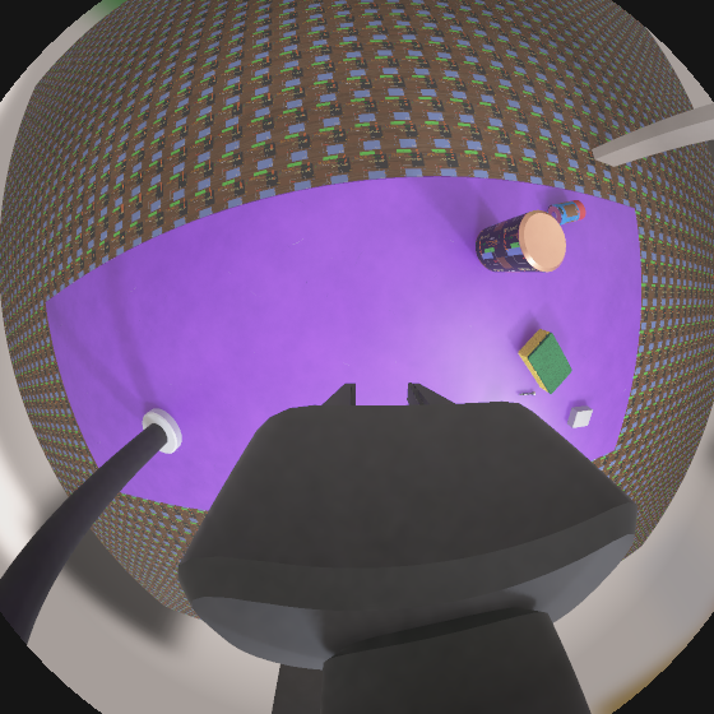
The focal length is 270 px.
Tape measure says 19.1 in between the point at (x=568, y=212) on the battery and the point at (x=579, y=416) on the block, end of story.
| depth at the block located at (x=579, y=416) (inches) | 20.5 |
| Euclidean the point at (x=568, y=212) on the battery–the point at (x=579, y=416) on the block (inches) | 19.1 |
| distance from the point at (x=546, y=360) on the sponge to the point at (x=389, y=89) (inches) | 75.1 |
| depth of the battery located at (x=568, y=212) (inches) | 14.9 |
